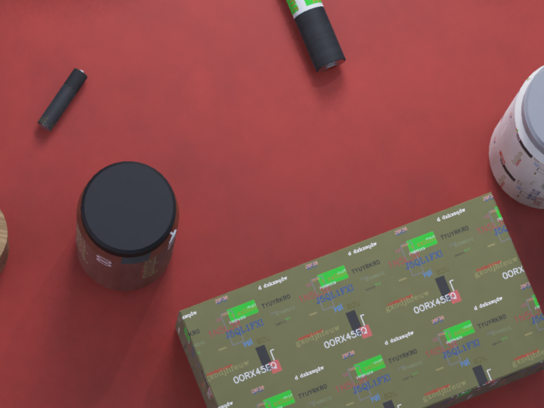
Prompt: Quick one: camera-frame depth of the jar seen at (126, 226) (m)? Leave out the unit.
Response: 1.6

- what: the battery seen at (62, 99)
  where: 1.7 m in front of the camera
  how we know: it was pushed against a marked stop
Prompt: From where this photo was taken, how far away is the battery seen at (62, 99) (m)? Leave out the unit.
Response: 1.7

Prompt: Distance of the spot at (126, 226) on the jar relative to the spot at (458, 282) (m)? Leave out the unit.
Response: 0.2

